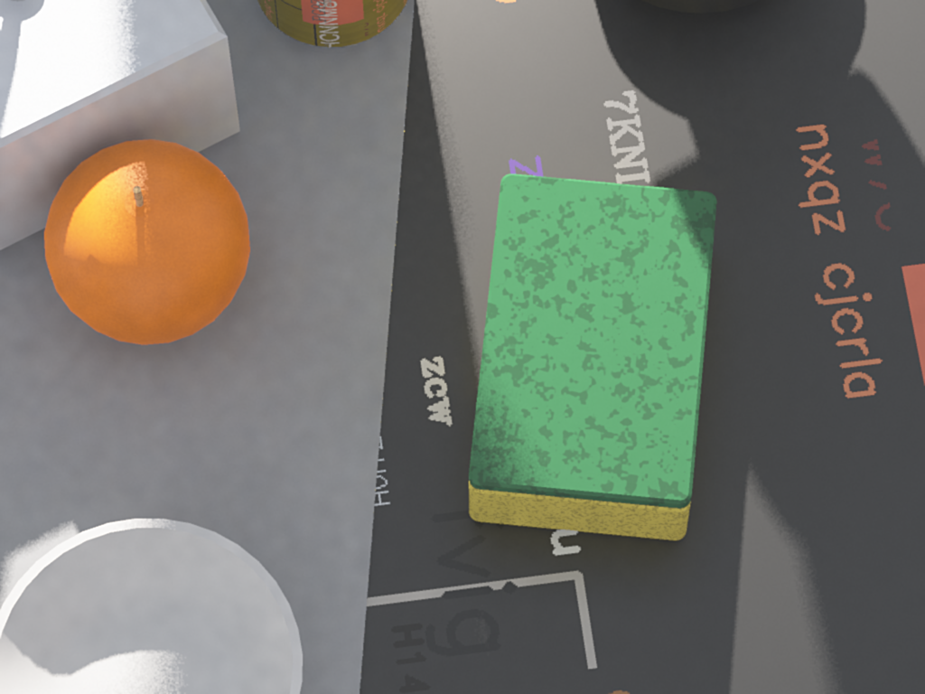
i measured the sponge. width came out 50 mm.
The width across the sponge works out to 50 mm.
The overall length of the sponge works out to 81 mm.
